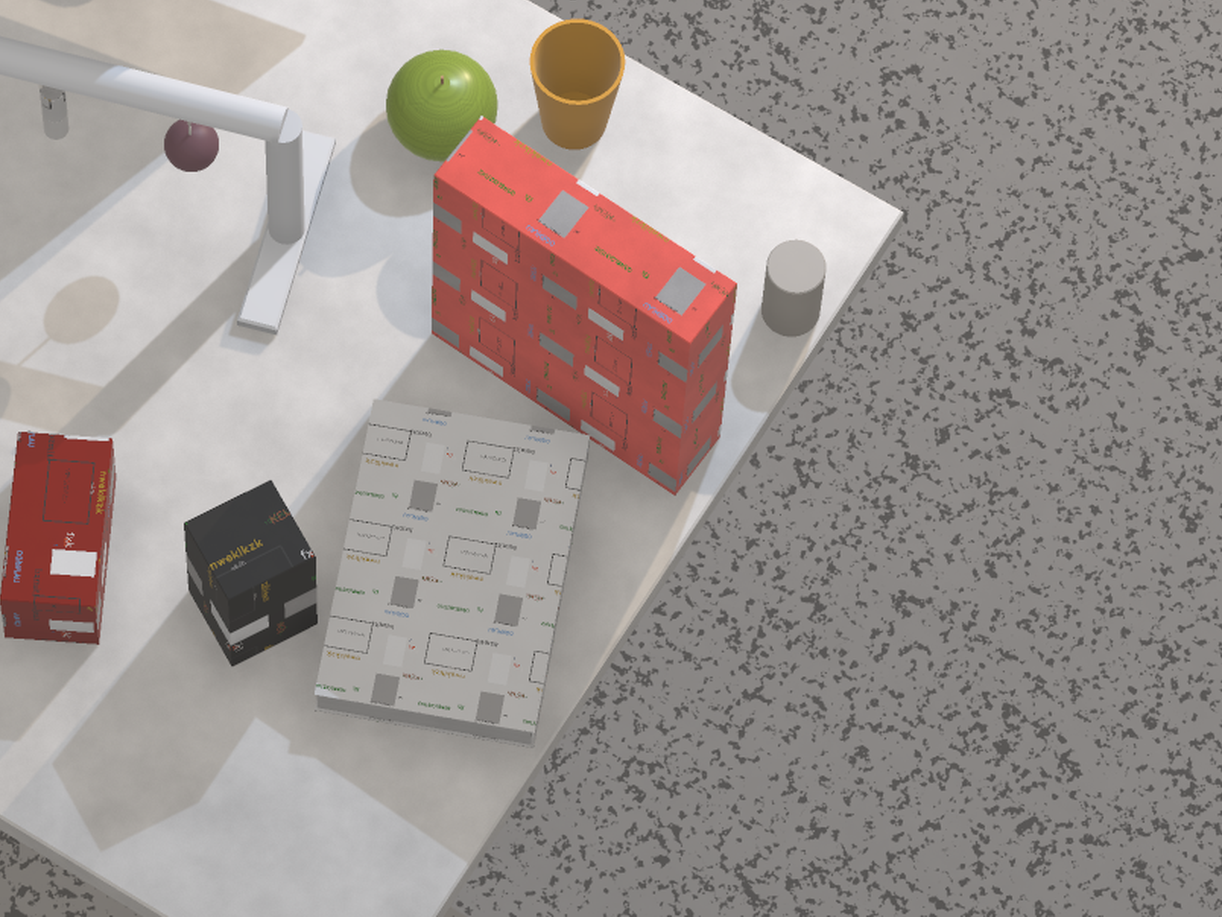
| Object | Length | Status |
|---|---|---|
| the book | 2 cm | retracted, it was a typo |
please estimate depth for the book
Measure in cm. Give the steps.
Real size ≈ 23.5 cm
Endpoints: (422, 728), (480, 418)
Apparent size = √((480 - 422)² + (728 - 418)²) = 315 px
Focal length ≈ 6870 px
Distance = focal length × real size / apparent size = 6870 × 23.5 / 315 = 512.5 cm
